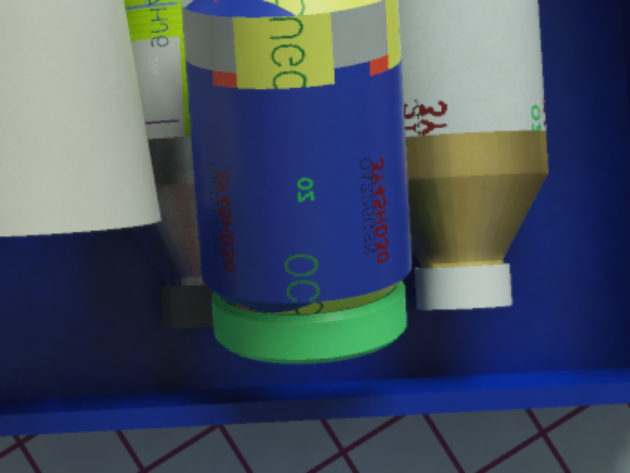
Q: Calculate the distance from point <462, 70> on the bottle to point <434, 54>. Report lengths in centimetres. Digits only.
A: 1
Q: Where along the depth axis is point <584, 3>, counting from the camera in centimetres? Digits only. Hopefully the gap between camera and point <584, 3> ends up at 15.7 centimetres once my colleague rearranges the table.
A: 77.5
